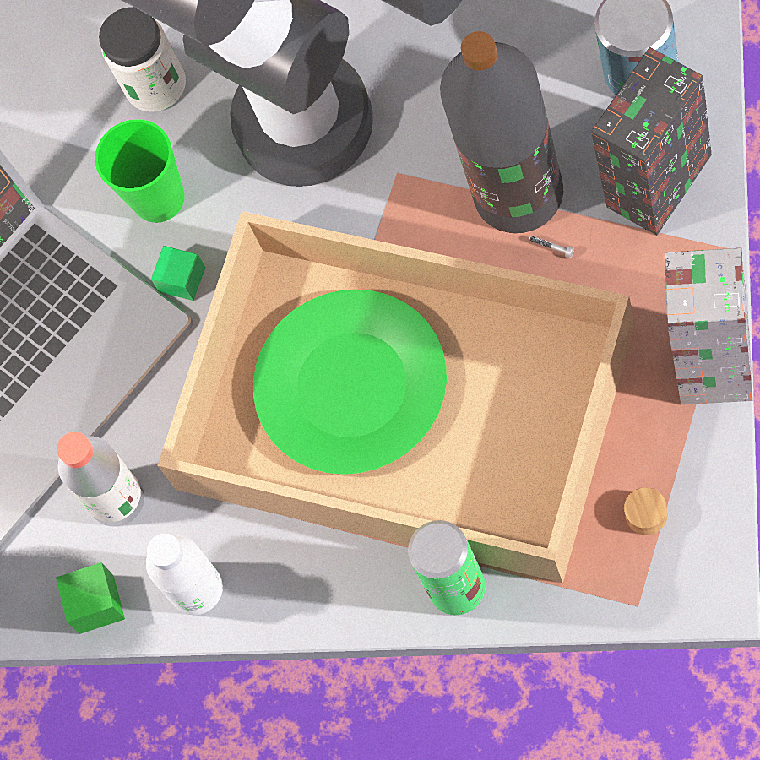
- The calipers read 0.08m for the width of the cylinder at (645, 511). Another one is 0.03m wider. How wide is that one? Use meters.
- 0.11m
